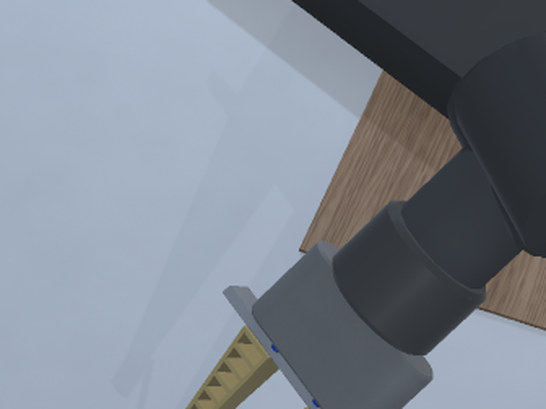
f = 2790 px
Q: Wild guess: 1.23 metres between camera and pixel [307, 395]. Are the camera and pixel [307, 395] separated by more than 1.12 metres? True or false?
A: true
